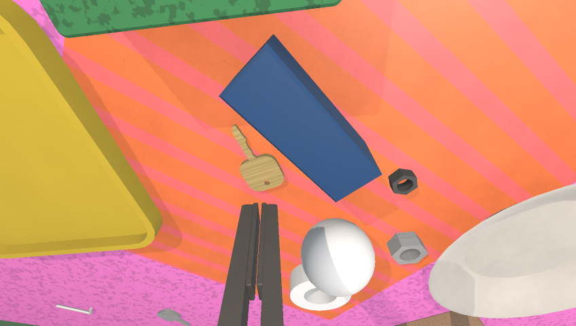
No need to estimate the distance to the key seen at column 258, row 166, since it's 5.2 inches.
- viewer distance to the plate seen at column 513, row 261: 6.9 inches.
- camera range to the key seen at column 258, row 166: 5.2 inches.
